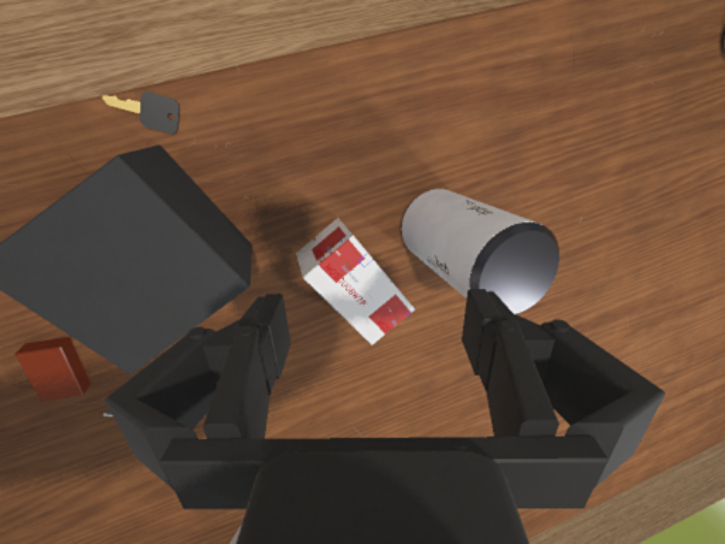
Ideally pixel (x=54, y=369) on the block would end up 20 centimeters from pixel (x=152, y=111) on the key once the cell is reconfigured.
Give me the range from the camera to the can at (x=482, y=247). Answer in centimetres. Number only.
20.3
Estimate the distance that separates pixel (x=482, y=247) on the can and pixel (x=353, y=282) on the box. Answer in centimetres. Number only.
10.1
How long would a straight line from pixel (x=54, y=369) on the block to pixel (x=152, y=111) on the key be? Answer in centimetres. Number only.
21.1
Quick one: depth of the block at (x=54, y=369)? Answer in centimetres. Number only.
26.2
